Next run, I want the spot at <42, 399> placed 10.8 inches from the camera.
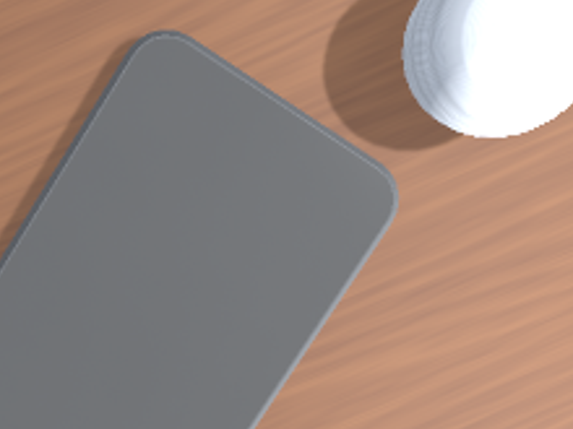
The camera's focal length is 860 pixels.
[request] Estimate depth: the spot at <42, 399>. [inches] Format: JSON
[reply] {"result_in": 7.8}
